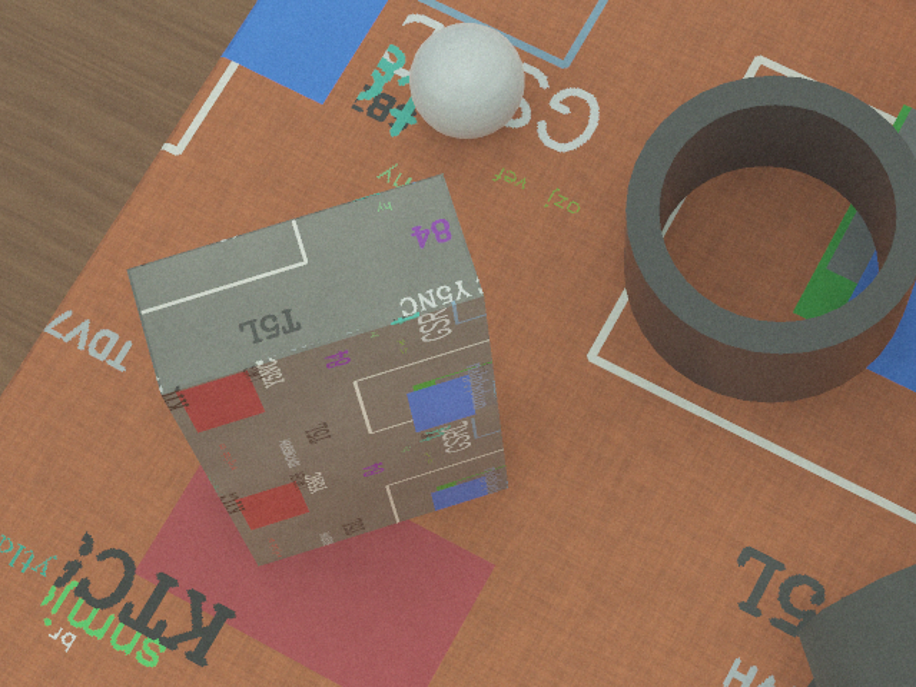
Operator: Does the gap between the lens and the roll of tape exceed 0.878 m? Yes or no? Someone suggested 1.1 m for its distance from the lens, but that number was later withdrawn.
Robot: no
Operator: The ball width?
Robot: about 0.039 m
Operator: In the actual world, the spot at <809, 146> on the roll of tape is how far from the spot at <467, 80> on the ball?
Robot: about 0.118 m
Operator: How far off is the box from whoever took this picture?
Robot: about 0.582 m
